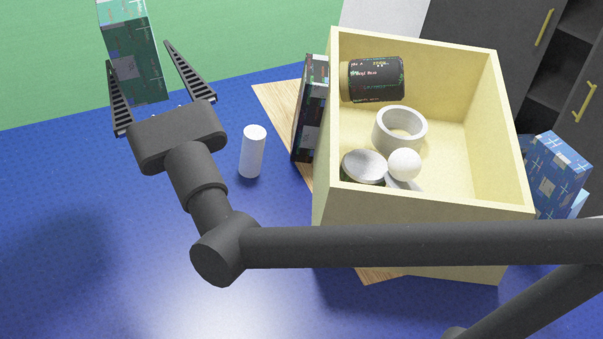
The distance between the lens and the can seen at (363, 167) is 54.1 in.
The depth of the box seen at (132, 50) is 40.7 in.
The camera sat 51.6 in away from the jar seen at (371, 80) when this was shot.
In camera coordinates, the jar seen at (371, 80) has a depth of 51.6 in.
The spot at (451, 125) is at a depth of 61 in.
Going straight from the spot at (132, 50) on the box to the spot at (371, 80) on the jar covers 16.9 in.
